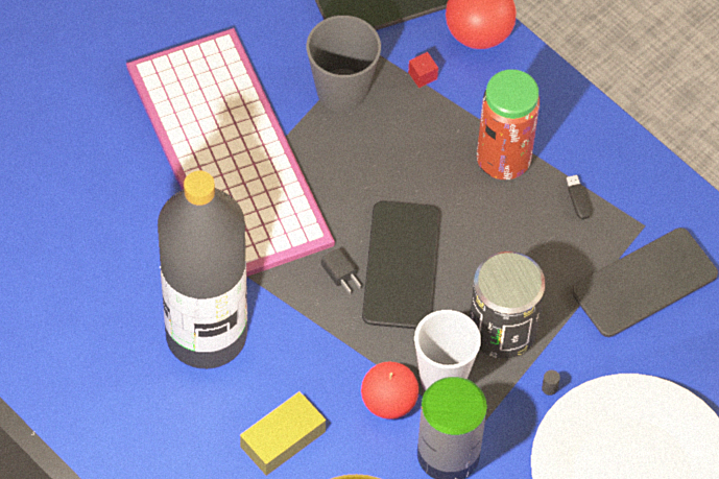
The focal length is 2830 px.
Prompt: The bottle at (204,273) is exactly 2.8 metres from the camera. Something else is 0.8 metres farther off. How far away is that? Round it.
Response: Going by the figure you gave, it's 3.6 metres.

